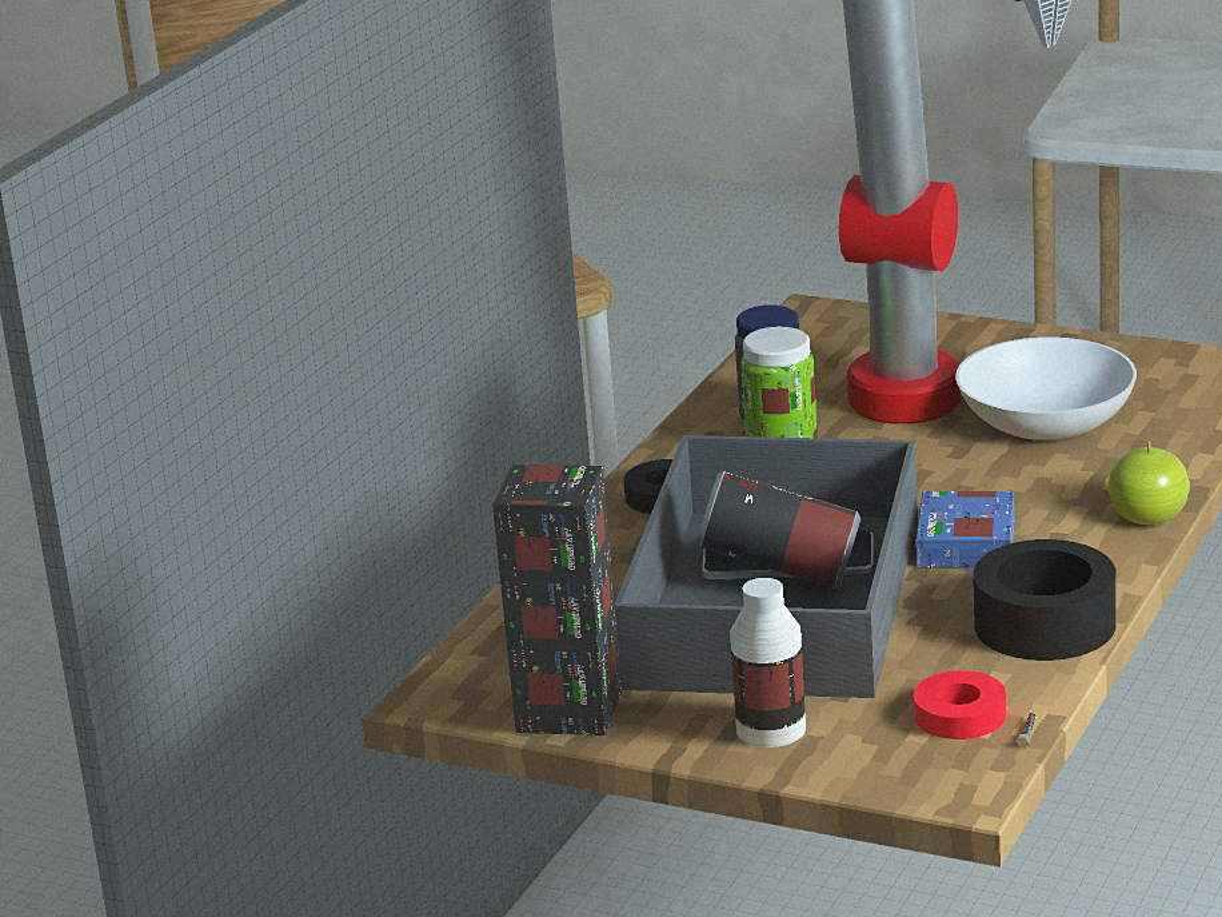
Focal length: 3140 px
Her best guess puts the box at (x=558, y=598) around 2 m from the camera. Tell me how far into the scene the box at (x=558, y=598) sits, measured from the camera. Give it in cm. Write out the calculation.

True size: about 8.3 cm
Endpoints: (503, 604), (612, 595)
Size in the image = sqrt((612 - 503)^2 + (604 - 595)^2) = 109 px
Depth = focal length * true size / size in the image = 3140 * 8.3 / 109 = 239.1 cm
